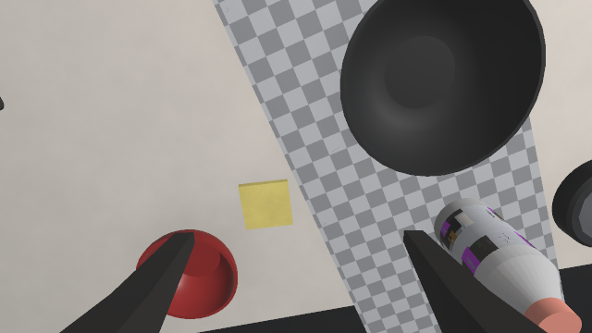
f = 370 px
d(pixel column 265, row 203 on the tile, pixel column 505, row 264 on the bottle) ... 20.1 centimetres
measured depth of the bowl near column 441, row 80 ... 30.9 centimetres
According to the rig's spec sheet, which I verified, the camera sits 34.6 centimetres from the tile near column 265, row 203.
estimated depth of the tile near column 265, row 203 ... 34.6 centimetres
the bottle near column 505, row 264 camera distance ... 26.7 centimetres
